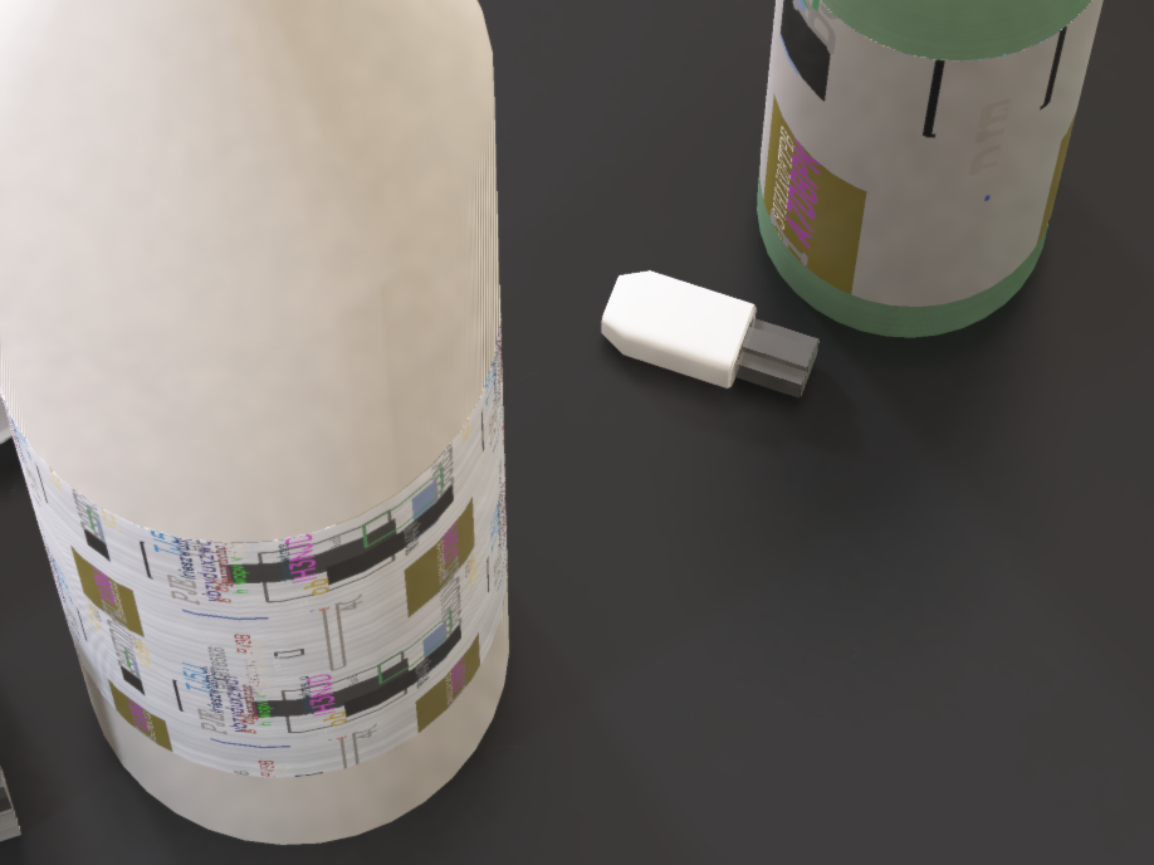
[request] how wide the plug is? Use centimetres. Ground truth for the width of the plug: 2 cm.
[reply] 2 cm wide.
